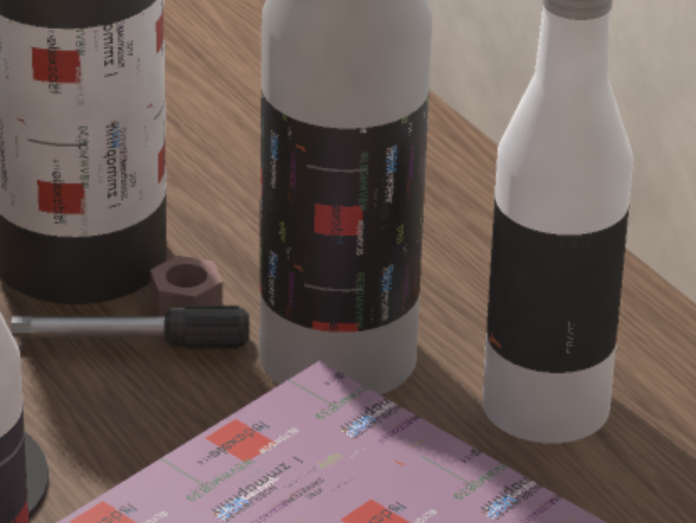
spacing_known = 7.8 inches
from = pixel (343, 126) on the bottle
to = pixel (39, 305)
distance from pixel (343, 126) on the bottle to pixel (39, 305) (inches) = 7.8
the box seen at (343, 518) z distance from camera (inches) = 40.6
